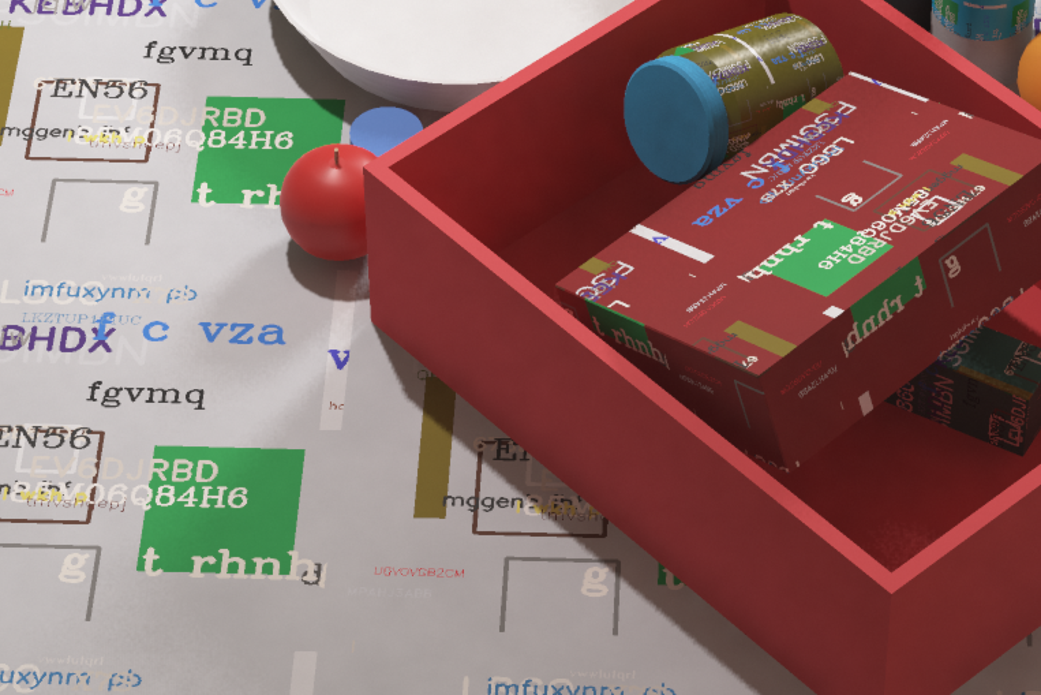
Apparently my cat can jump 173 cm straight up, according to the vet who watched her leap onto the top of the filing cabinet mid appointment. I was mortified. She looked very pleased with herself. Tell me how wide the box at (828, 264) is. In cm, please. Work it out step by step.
Depth ≈ 224.9 cm
Edge pixels: (661, 387), (1001, 125)
Size in the image = √((1001 - 661)² + (387 - 125)²) = 429 px
Focal length ≈ 4320 px
Real size = depth · size in the image / focal length = 224.9 · 429 / 4320 = 22.3 cm
